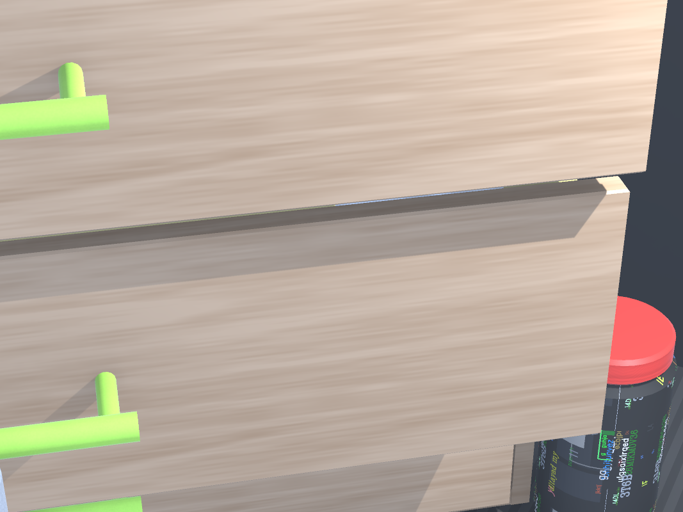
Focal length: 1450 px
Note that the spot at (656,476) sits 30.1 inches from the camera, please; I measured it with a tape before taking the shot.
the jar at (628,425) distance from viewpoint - 28.7 inches
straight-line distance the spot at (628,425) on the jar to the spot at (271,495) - 7.4 inches
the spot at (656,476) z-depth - 30.1 inches
